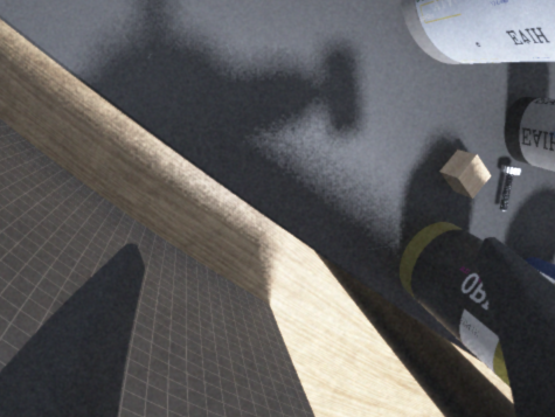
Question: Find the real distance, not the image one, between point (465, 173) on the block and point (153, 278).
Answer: 0.758 metres

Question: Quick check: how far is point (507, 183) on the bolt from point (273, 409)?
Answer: 0.629 metres

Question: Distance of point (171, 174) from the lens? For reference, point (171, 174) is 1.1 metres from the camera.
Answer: 1.1 metres

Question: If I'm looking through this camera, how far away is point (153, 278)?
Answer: 0.887 metres

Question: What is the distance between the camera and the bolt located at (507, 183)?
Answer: 0.245 metres

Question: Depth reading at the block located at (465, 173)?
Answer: 0.22 metres

